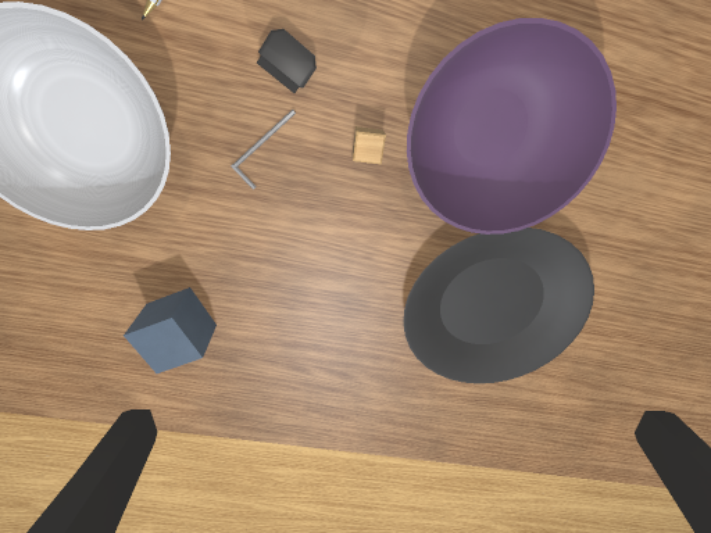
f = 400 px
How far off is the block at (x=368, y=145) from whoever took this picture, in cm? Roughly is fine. 31 cm
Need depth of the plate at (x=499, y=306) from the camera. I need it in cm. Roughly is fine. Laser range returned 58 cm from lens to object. 58 cm
